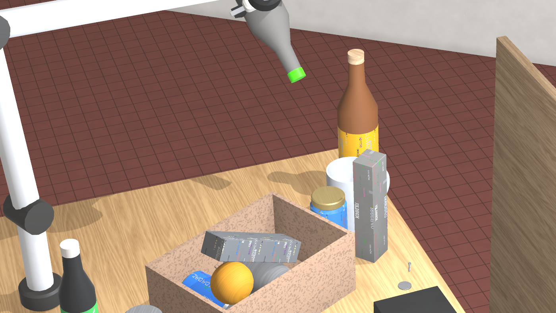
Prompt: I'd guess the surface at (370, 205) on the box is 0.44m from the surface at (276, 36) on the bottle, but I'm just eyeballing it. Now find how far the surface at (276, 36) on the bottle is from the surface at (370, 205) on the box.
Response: approx. 0.36m

